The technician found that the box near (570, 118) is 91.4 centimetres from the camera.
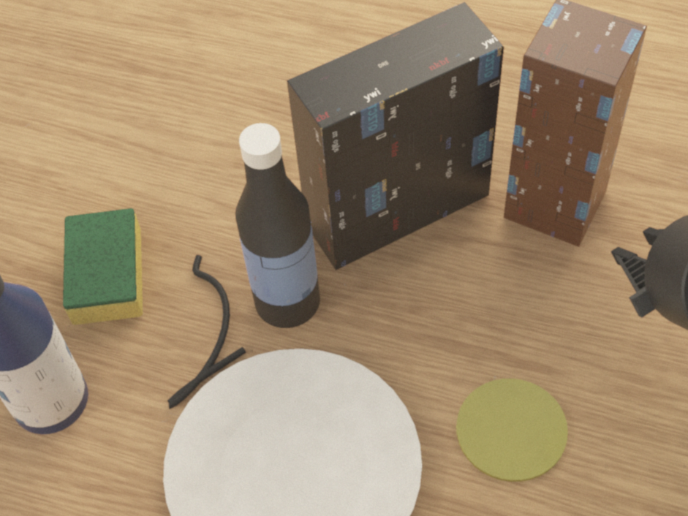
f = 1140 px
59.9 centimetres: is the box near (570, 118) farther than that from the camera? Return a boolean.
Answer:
true
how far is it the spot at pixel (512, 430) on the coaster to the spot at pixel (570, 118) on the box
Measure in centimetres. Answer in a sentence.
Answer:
I get 26.2 centimetres.
